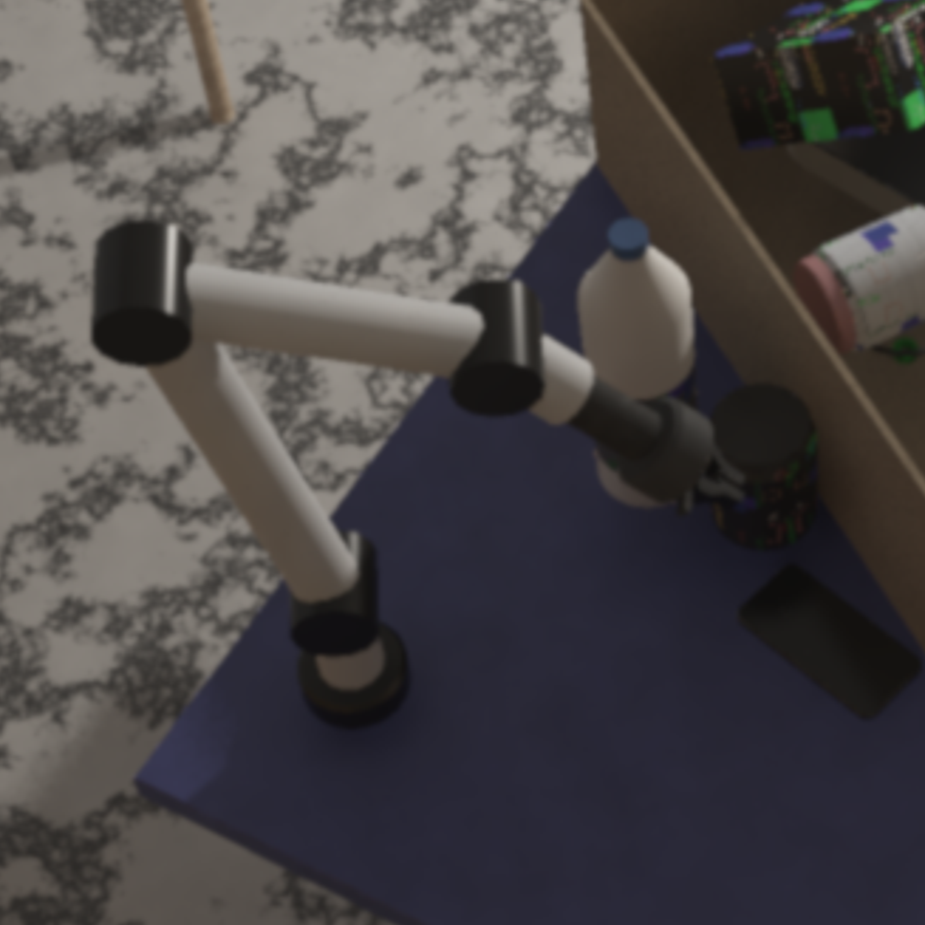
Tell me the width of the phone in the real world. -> Edge to edge, the phone spans 7 cm.
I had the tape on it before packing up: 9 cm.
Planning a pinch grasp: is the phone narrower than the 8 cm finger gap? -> nope
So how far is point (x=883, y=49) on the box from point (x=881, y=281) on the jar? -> A string stretched from point (x=883, y=49) on the box to point (x=881, y=281) on the jar would measure 26 cm.
